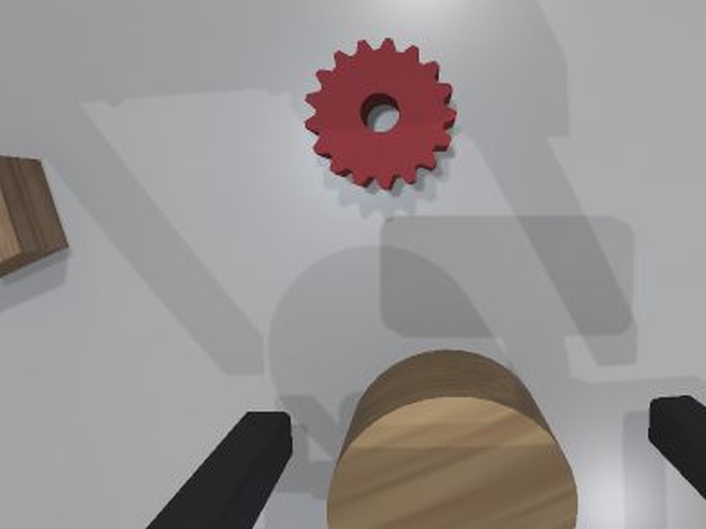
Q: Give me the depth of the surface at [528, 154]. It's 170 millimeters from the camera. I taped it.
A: 170 millimeters
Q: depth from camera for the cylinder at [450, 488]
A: approx. 134 millimeters
